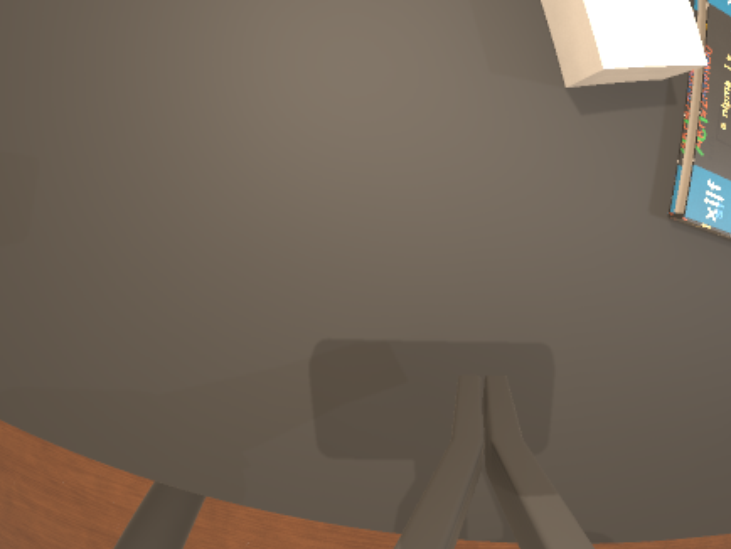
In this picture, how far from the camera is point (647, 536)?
Roughly 16cm
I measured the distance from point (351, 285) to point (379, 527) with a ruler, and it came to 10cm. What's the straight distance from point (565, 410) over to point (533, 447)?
Roughly 2cm
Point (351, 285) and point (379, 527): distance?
10cm
